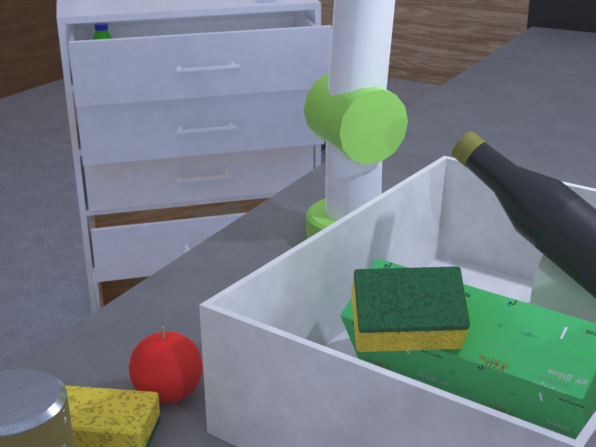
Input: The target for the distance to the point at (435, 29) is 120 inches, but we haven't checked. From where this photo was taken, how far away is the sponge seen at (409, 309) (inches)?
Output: 27.9 inches
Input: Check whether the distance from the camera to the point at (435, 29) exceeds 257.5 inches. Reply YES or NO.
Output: NO
